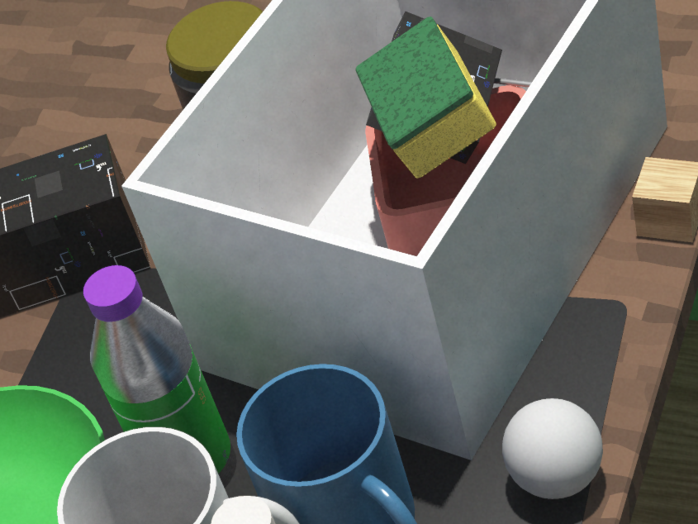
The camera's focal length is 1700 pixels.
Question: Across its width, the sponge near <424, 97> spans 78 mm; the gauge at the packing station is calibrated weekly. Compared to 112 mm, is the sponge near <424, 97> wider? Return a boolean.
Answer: False

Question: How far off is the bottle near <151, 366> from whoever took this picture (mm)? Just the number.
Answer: 1217

